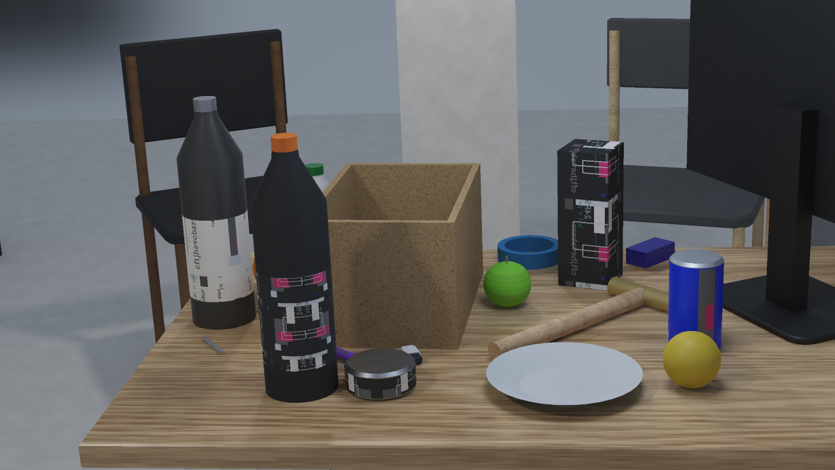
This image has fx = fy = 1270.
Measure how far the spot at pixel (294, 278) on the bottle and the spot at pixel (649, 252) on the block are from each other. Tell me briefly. Close to 2.2 feet.
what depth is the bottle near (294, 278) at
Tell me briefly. Approximately 4.7 feet.
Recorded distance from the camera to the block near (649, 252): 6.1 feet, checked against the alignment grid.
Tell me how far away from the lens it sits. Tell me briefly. Using the given value, 6.1 feet.
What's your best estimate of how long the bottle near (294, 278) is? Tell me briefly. 1 foot.
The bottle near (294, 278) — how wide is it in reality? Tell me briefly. 0.3 feet
